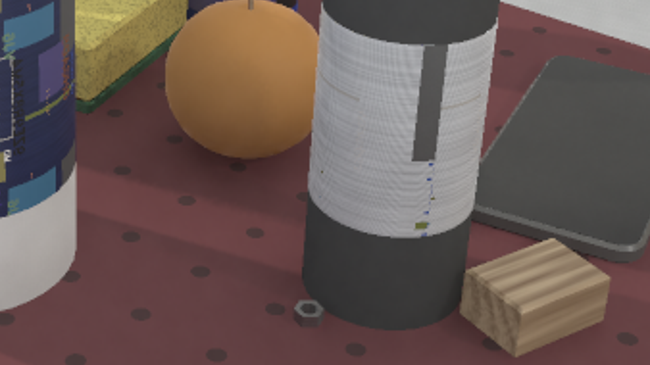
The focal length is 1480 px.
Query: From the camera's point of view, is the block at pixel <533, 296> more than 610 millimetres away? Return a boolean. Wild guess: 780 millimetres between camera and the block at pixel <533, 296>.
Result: false
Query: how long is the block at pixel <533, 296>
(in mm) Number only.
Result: 49
